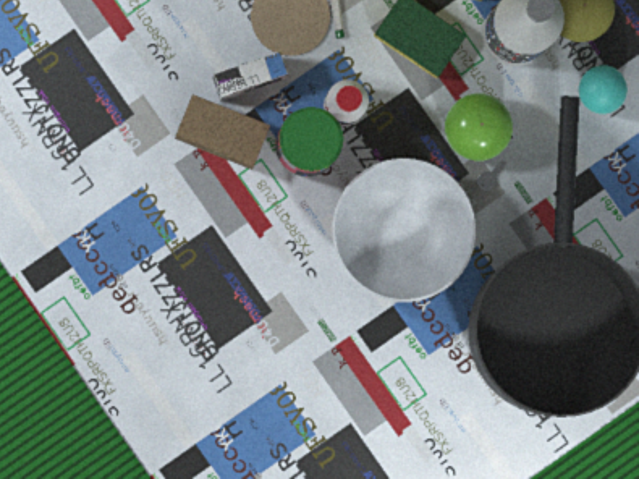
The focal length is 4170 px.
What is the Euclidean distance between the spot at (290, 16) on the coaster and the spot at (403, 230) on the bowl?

approx. 0.28 m

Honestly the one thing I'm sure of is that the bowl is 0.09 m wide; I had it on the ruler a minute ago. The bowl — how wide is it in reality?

0.09 m

